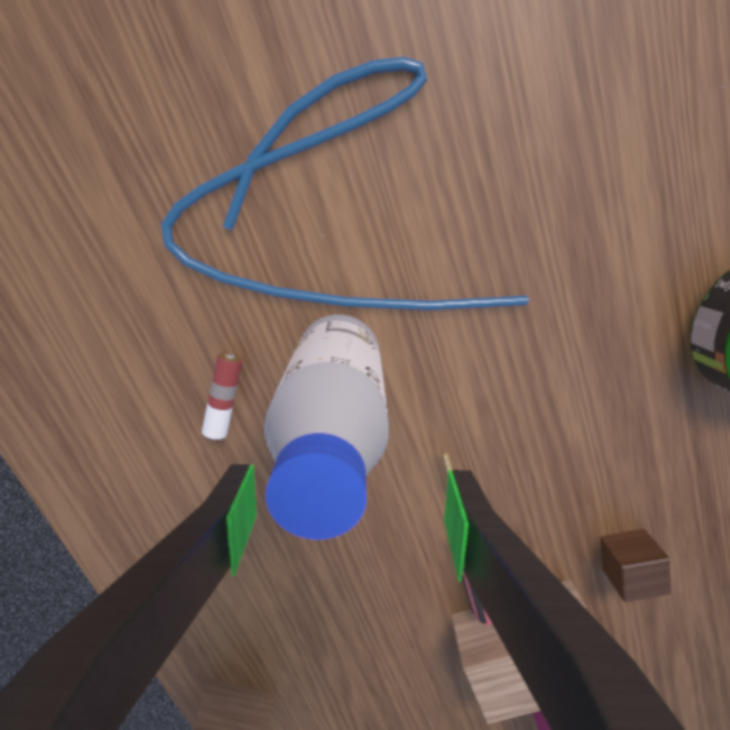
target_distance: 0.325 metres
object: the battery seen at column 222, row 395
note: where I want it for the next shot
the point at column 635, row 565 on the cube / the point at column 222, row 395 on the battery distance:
0.271 metres.
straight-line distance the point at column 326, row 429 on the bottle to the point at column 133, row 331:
0.171 metres.
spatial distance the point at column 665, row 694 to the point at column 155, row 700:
1.366 metres.
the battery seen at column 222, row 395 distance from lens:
0.262 metres.
